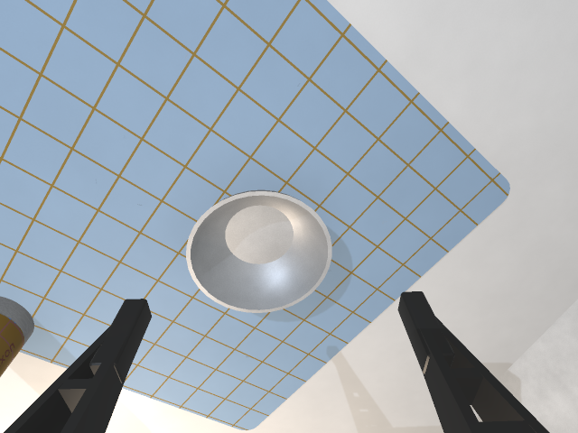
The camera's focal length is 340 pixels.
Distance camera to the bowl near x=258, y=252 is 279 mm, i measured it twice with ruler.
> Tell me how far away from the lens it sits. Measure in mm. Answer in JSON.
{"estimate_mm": 279}
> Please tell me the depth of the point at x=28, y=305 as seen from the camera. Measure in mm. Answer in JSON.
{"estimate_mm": 285}
